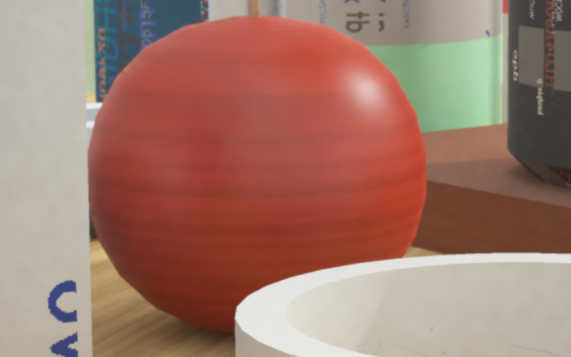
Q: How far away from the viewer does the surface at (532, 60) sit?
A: 474 millimeters.
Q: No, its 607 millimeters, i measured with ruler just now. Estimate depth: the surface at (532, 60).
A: 607 millimeters.
